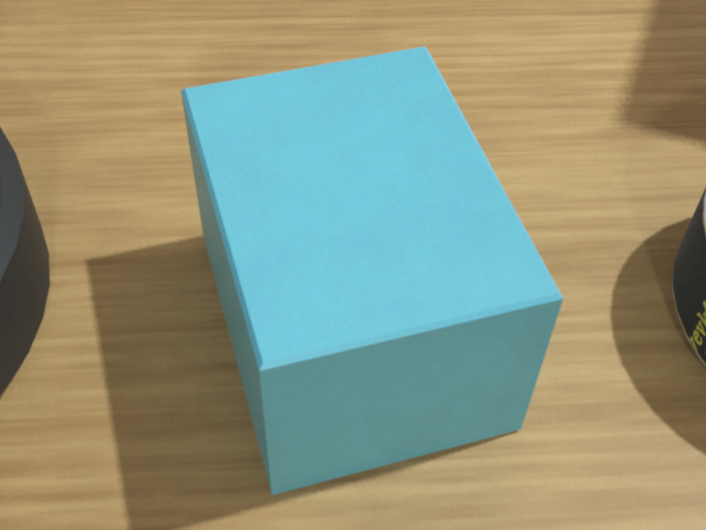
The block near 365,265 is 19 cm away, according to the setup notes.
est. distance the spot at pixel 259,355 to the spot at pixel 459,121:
7.7 cm.
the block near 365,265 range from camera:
19 cm.
